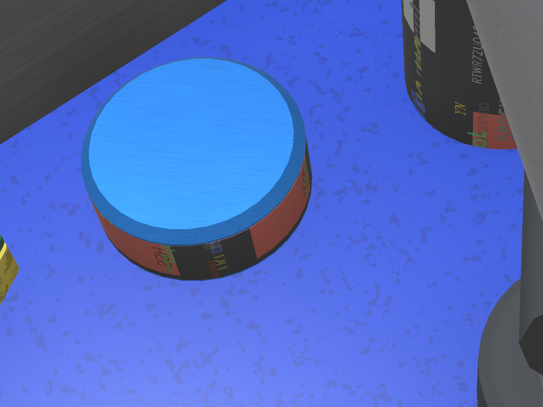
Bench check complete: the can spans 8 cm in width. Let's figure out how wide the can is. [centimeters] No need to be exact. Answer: 8
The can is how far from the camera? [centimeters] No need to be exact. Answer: 45
